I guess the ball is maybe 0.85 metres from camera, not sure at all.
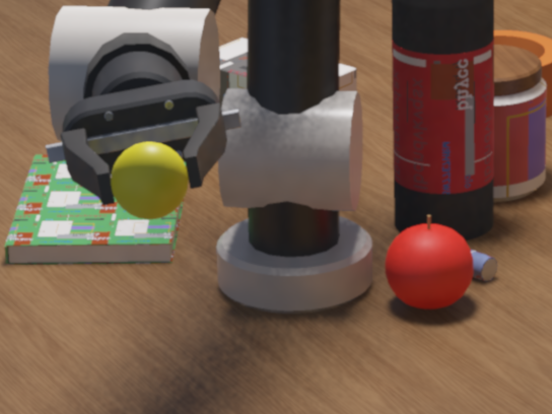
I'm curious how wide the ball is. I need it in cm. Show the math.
Distance from the camera ≈ 139.1 cm
Edge pixels: (111, 180), (187, 180)
Span in pixels = 187 - 111 = 76 px
Focal length ≈ 2720 px
True span = distance from the camera * span in pixels / focal length = 139.1 * 76 / 2720 = 3.9 cm
